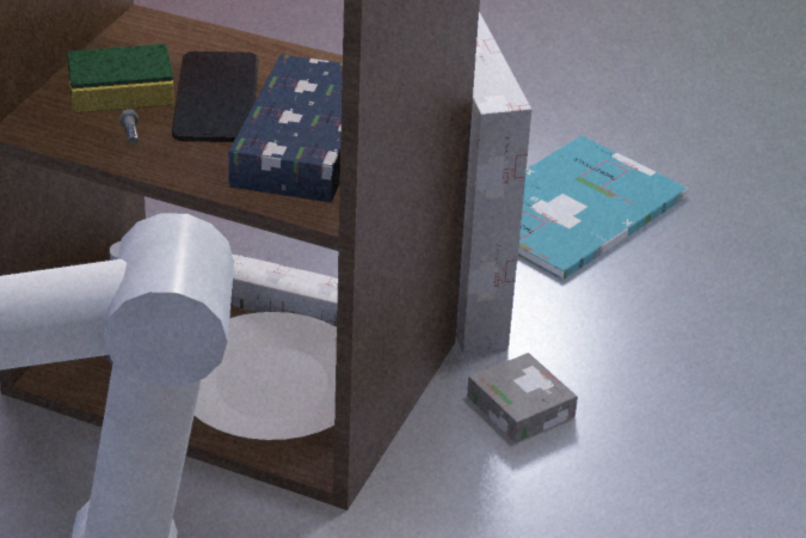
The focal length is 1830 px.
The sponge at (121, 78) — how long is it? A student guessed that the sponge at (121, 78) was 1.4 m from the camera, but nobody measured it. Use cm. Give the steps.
Depth: about 170.7 cm
Edges: (69, 82), (172, 74)
Apparent span = sqrt((172 - 69)^2 + (82 - 74)^2) = 103 px
True span = depth * apparent span / focal length = 170.7 * 103 / 1830 = 9.6 cm
